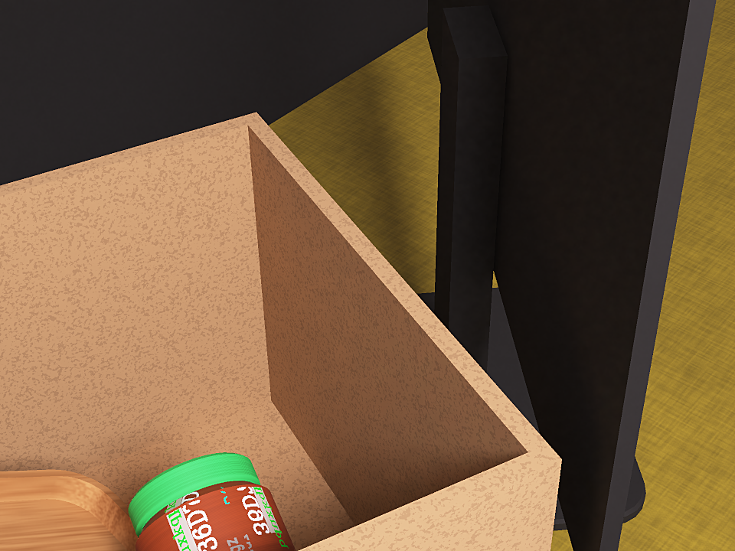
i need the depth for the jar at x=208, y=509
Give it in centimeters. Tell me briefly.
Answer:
Roughly 56.1 cm from the viewpoint.
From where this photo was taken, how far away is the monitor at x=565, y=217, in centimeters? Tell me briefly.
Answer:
Around 55 cm.
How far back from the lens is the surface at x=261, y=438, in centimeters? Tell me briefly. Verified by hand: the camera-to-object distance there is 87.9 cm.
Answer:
The camera is 87.9 cm from the surface at x=261, y=438.
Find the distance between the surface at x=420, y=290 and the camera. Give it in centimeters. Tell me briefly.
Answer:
It's 100.4 cm away.
